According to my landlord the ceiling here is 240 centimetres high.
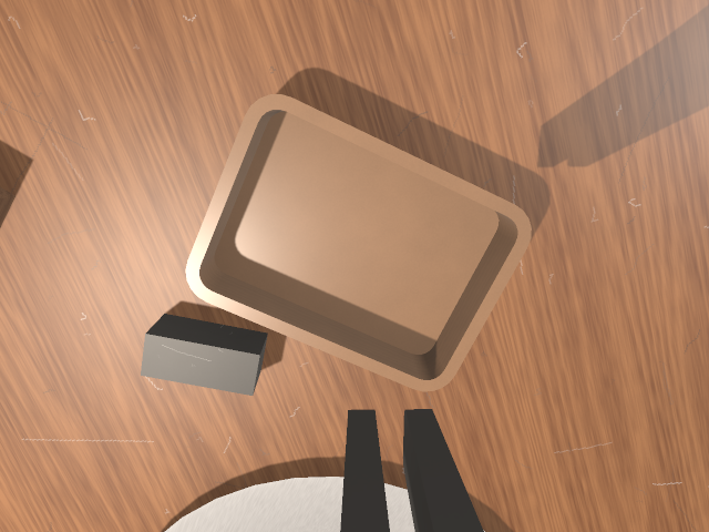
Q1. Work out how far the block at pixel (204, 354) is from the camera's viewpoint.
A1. 24.1 centimetres

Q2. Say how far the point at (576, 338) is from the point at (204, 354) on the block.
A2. 19 centimetres

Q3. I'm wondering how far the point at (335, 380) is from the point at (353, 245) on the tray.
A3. 7.6 centimetres

